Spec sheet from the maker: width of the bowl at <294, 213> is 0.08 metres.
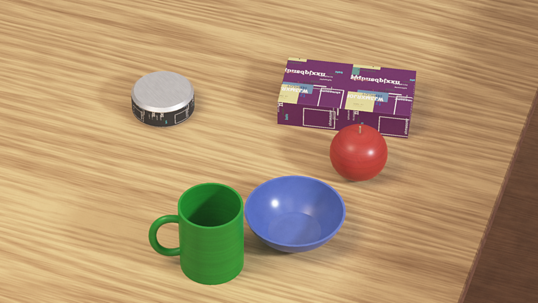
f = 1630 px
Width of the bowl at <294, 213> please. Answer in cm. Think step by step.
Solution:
Real size ~ 8.0 cm (given)
No estimate is needed, so the answer is 8.0 cm.
